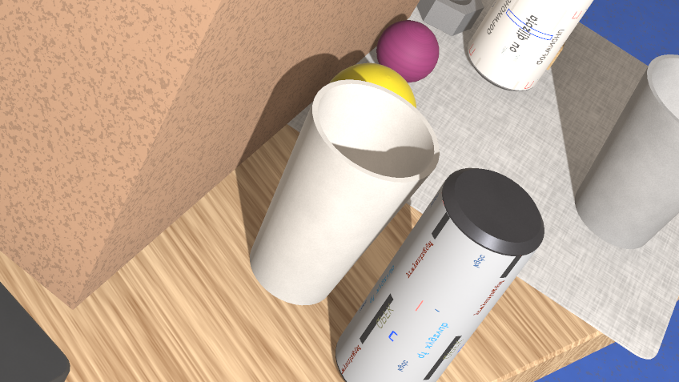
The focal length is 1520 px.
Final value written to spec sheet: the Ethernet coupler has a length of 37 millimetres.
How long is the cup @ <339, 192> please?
Roughly 123 millimetres.
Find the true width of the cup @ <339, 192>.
Roughly 59 millimetres.
